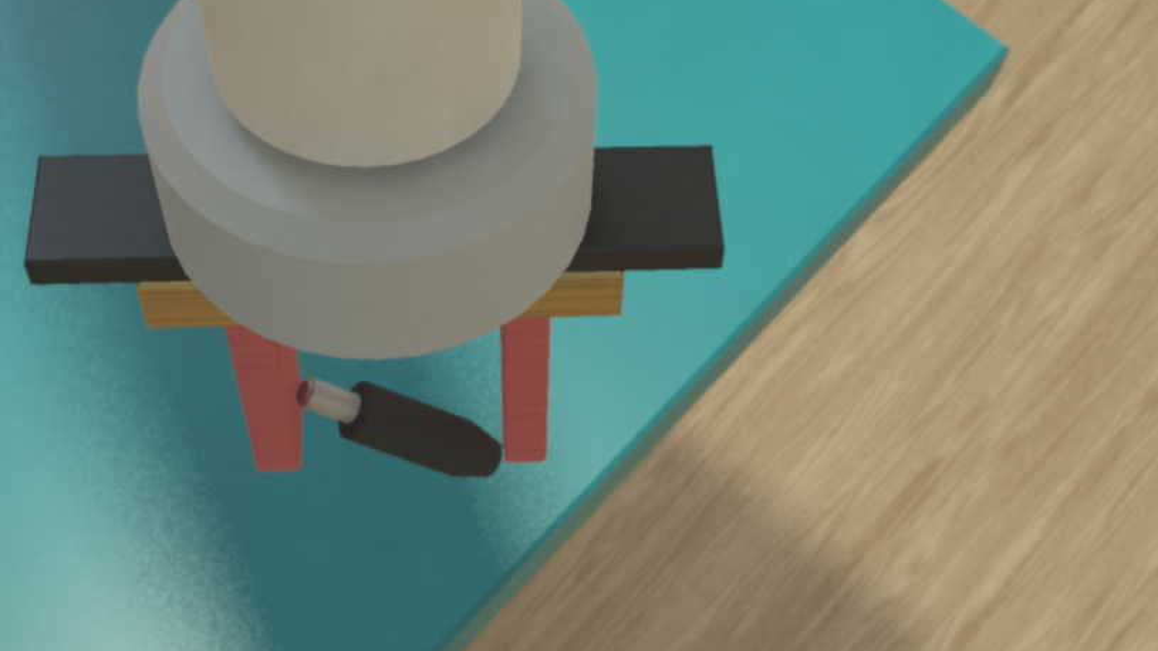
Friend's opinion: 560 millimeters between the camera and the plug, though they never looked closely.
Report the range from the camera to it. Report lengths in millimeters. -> about 327 millimeters
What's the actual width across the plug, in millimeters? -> about 11 millimeters
